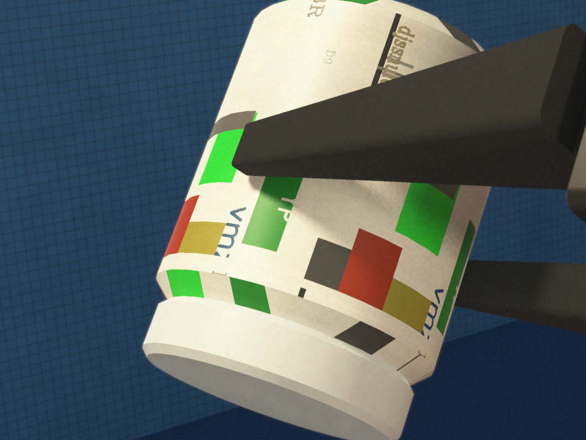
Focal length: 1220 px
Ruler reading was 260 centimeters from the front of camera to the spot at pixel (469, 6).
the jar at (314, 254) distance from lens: 25 centimeters
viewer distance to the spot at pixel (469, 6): 260 centimeters
